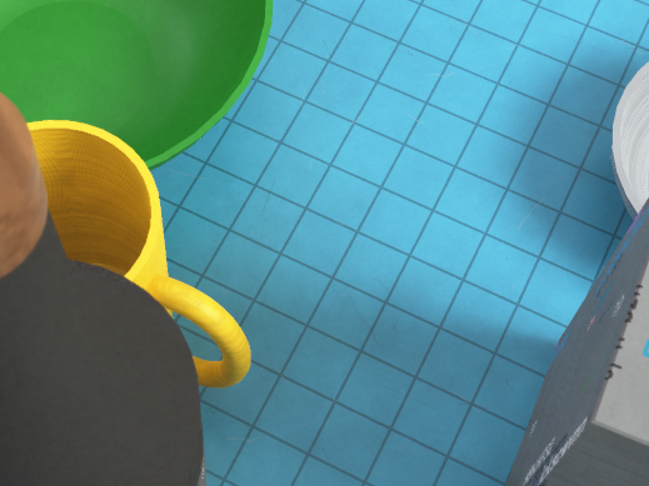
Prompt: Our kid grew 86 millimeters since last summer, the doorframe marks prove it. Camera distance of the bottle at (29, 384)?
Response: 238 millimeters.

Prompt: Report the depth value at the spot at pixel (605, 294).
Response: 409 millimeters.

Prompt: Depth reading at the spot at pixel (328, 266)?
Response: 518 millimeters.

